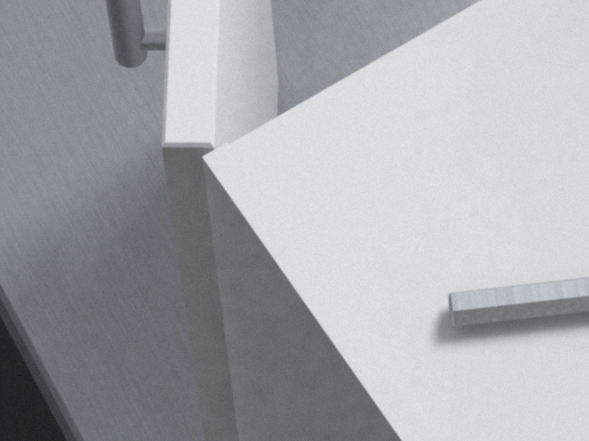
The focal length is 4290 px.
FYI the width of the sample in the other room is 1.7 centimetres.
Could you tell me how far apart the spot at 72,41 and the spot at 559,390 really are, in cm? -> Approx. 42.4 centimetres.
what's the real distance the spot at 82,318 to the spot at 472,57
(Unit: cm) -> Approx. 32.5 centimetres.
